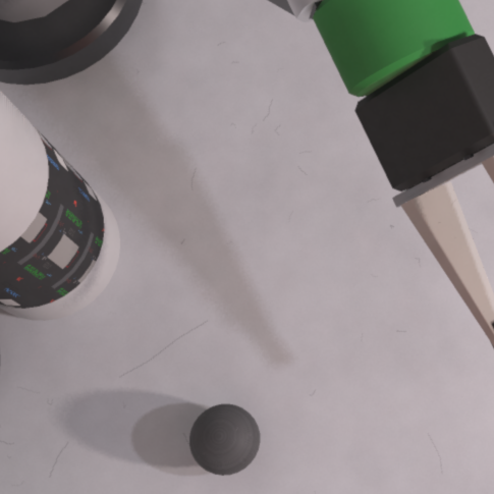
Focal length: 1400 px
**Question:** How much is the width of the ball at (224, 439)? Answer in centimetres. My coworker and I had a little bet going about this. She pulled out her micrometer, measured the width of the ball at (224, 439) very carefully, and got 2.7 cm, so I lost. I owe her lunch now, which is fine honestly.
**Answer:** 2.7 cm

